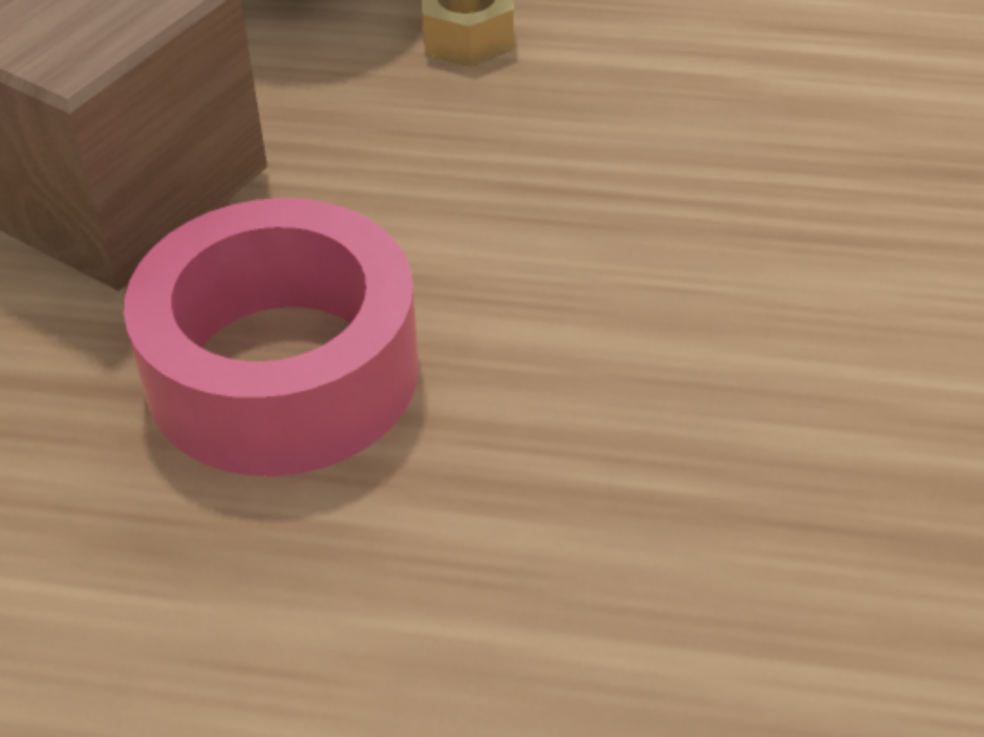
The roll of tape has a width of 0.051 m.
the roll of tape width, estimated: 0.051 m.
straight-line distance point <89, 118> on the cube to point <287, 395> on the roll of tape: 0.068 m.
